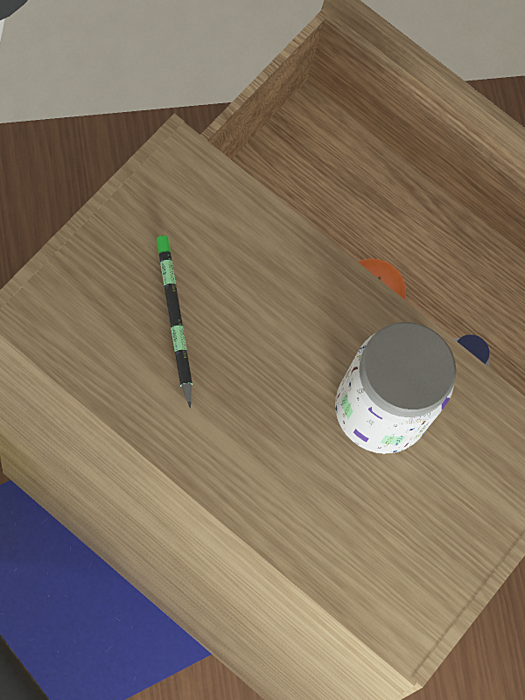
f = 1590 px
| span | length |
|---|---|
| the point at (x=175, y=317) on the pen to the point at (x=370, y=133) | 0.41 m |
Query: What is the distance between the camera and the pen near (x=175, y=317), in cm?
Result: 142.9 cm
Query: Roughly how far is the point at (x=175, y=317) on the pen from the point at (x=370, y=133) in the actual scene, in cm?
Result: 41 cm
